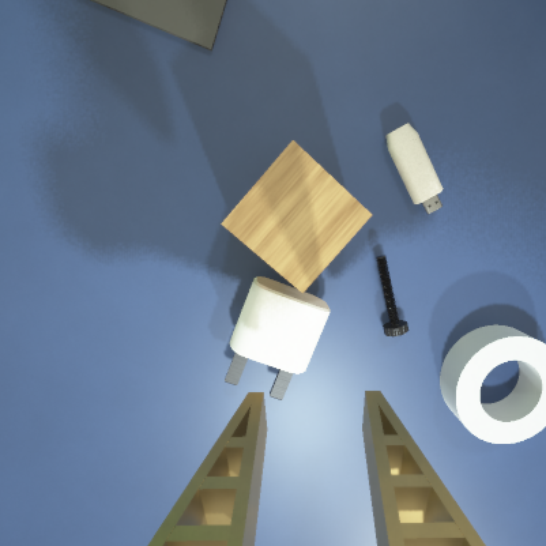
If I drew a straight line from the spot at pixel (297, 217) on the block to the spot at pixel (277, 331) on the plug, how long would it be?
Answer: ~5.1 cm
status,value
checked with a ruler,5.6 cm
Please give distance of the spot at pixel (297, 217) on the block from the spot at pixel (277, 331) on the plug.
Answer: 5.6 cm
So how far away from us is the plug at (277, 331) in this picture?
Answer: ~18.9 cm
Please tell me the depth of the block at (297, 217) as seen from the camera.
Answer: ~16.6 cm
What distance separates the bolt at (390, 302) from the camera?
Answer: ~20.8 cm
